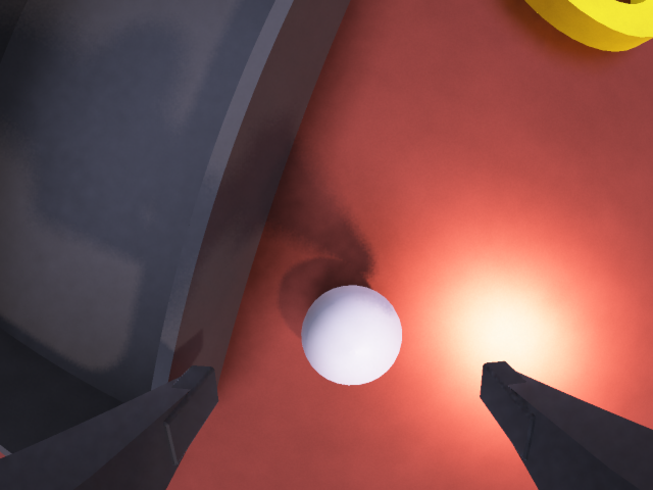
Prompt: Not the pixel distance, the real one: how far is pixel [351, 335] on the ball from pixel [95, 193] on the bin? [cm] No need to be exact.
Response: About 14 cm.

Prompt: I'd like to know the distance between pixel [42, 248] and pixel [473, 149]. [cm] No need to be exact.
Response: About 23 cm.

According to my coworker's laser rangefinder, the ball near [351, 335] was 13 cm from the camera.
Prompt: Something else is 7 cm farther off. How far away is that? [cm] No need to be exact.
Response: 20 cm.

